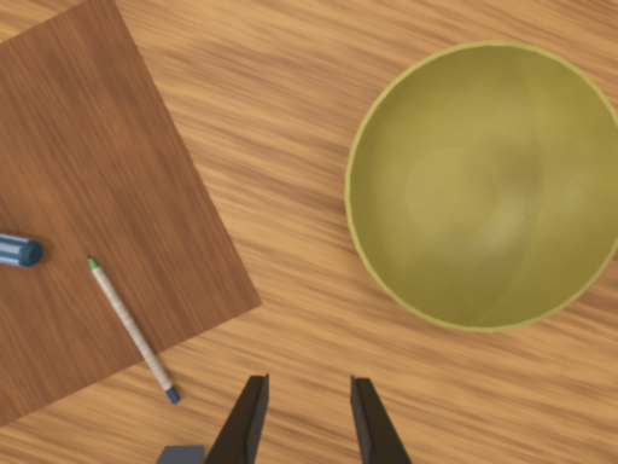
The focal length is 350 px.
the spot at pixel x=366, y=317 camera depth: 28.3 cm.
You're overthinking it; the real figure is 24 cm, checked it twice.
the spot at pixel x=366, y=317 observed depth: 24 cm.
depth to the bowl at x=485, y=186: 23.1 cm.
